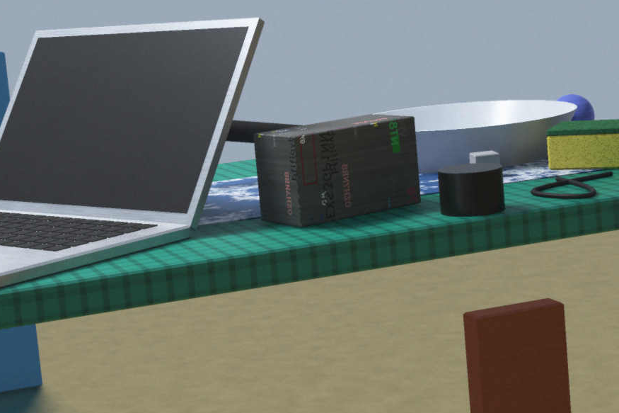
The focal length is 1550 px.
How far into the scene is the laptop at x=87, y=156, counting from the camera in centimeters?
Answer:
Approx. 143cm.
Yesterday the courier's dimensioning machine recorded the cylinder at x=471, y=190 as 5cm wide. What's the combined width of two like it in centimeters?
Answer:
10cm.
